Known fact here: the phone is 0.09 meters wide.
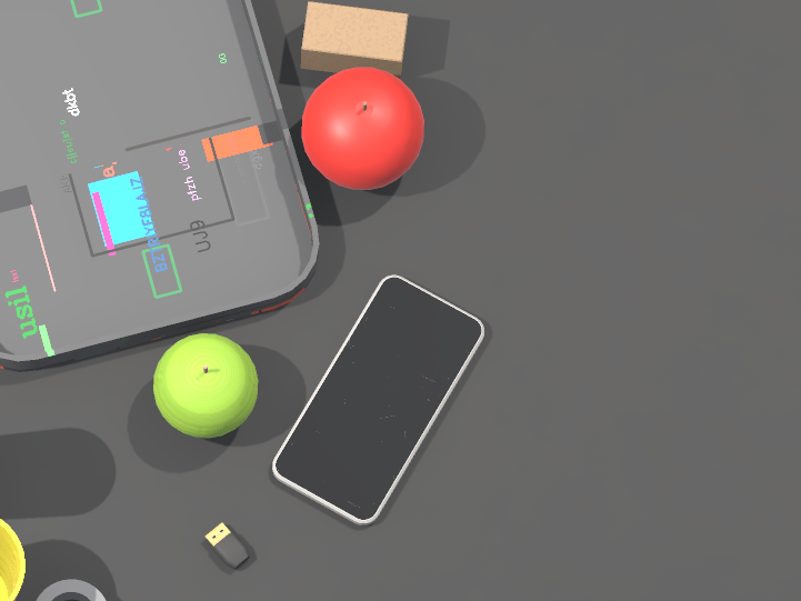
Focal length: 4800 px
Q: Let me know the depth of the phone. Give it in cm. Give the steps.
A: Actual span ≈ 9.0 cm, as given
Edges: (328, 369), (429, 429)
Apparent span = √((429 - 328)² + (429 - 369)²) = 117 px
Distance = focal length × actual span / apparent span = 4800 × 9.0 / 117 = 369.2 cm
